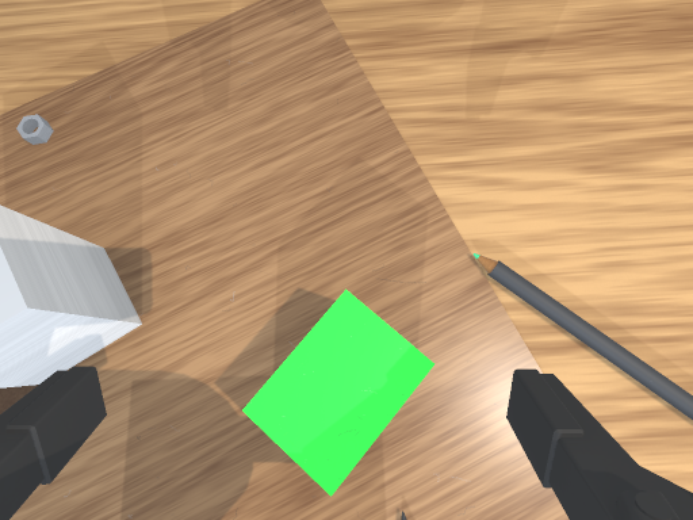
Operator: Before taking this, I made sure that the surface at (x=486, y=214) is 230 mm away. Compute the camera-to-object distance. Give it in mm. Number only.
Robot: 230
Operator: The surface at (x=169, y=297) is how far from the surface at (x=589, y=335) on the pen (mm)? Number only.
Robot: 222
